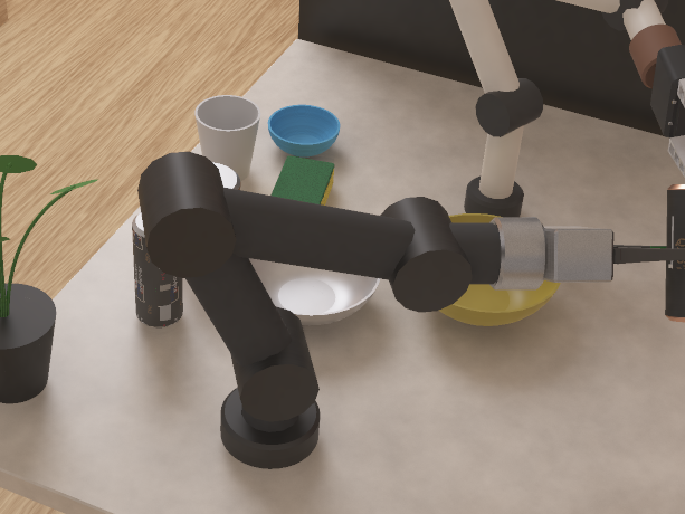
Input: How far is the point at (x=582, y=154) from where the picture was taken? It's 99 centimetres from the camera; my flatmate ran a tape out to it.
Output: It's 99 centimetres.
